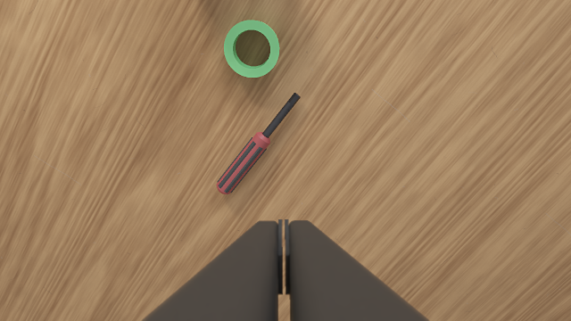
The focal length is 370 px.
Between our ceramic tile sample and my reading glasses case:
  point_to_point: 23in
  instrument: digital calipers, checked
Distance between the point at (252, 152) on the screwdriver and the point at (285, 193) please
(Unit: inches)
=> 2.5in
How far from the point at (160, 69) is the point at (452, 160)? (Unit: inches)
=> 11.7in
